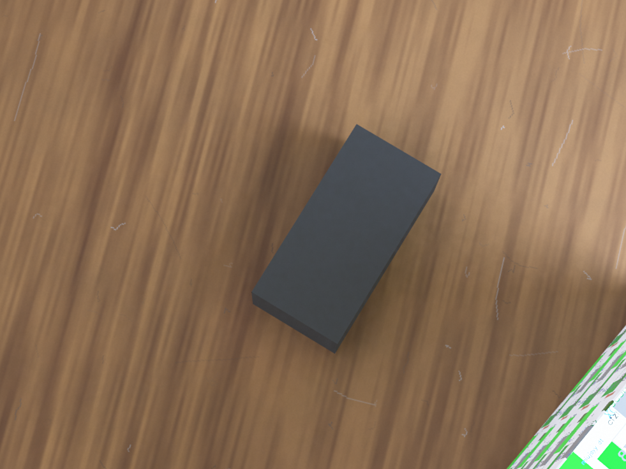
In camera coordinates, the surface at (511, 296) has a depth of 85 cm.
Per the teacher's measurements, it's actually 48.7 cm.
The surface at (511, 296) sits 48.7 cm from the camera.
